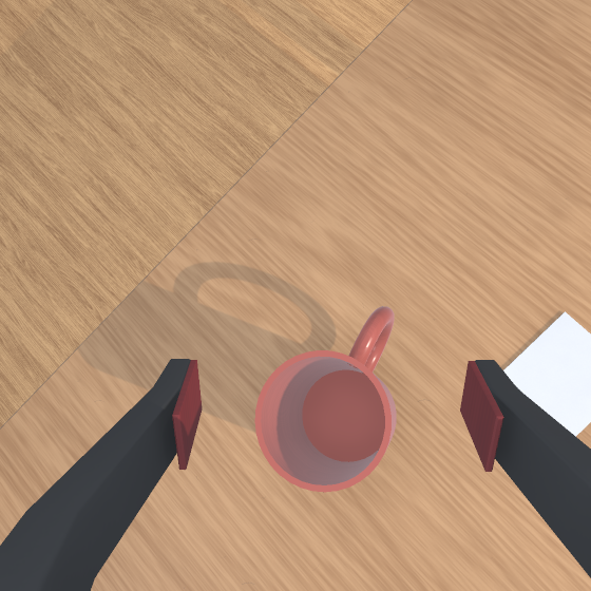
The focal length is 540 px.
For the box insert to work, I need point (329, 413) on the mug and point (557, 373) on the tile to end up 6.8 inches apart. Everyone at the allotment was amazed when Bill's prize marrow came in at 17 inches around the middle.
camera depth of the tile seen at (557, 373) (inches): 13.4
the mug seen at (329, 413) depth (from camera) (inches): 14.3
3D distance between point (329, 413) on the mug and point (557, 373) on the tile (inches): 5.8
